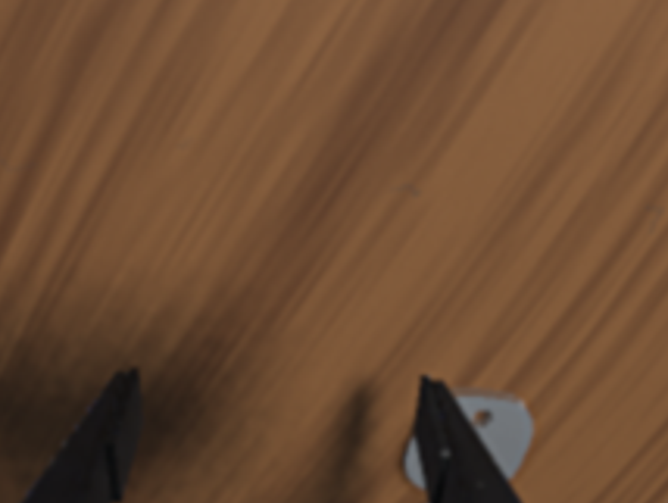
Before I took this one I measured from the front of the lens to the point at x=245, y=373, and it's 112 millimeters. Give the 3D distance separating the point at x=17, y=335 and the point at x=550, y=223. It comes to 80 millimeters.
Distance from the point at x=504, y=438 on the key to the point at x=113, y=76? It comes to 79 millimeters.
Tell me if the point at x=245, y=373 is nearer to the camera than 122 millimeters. yes
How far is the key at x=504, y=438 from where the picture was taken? 117 millimeters from the camera.
